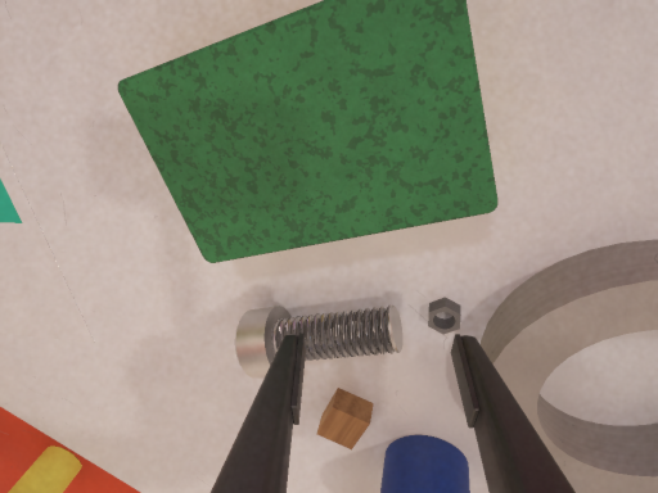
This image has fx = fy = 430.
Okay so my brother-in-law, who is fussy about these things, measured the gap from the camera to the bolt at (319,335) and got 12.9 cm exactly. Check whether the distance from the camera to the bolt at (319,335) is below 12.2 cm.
nope
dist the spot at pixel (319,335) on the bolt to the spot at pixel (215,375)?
roughly 6.8 cm
